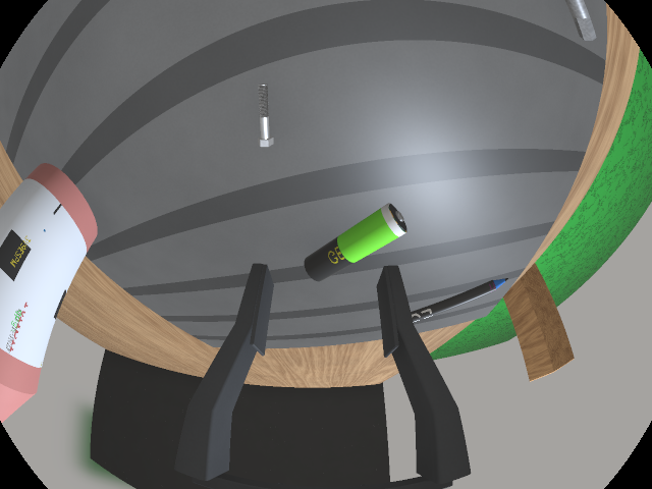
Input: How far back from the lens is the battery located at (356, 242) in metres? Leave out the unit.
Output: 0.095
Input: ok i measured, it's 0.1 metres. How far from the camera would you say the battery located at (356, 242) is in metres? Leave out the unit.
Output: 0.1
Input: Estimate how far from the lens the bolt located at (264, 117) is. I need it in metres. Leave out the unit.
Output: 0.066
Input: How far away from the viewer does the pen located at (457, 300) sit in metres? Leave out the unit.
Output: 0.168
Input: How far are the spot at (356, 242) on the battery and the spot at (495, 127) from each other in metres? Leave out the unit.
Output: 0.08
